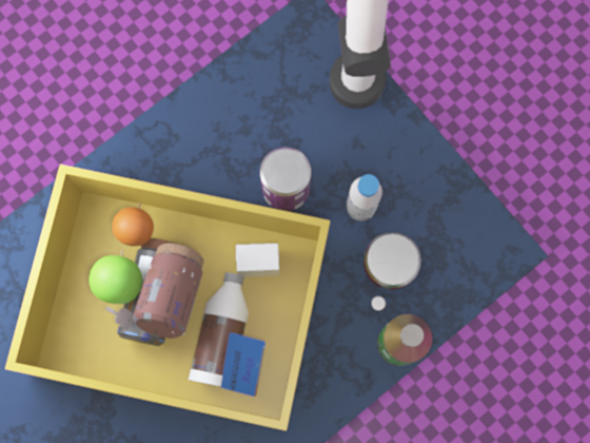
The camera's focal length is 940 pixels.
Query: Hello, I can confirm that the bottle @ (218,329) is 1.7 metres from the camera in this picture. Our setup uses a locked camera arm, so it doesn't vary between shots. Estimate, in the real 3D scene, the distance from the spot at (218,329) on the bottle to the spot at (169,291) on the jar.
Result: I get 0.14 metres.
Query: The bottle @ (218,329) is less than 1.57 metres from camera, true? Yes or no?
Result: no
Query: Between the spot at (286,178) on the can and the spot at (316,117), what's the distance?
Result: 0.22 metres
